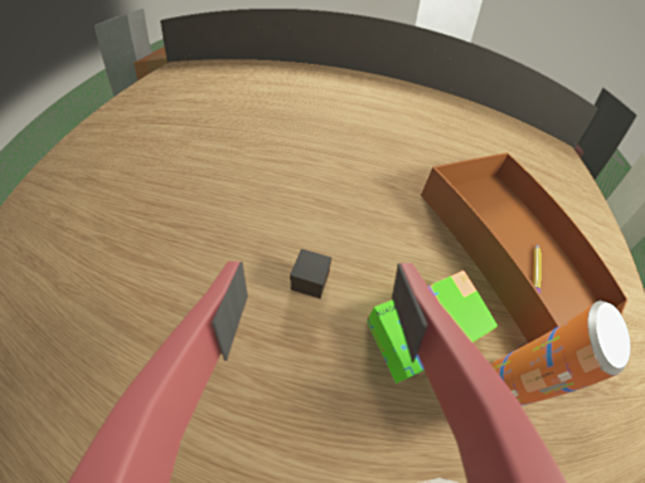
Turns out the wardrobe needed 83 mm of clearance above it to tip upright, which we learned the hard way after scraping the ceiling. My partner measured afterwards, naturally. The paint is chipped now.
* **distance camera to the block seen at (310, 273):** 238 mm
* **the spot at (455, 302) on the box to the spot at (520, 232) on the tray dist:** 201 mm
